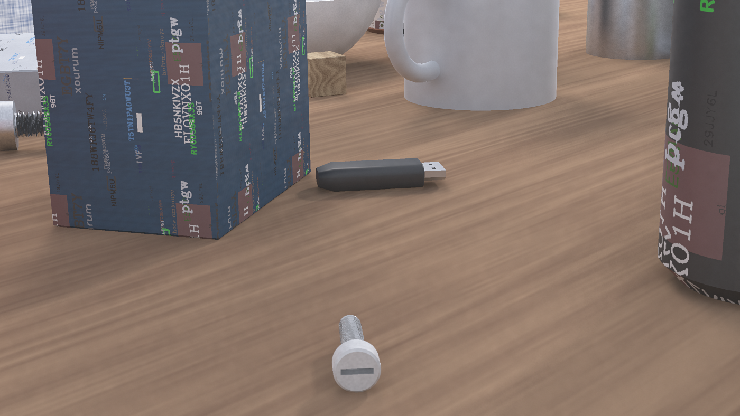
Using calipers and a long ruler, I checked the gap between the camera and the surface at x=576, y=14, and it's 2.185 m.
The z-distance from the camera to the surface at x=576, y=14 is 2.185 m.
